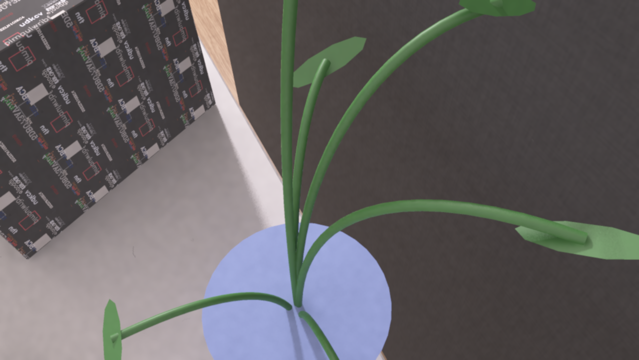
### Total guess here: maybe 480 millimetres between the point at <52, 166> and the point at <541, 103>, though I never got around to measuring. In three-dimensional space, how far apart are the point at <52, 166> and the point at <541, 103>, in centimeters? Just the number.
36.4

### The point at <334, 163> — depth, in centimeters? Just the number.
84.1

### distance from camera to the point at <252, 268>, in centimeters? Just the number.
31.7

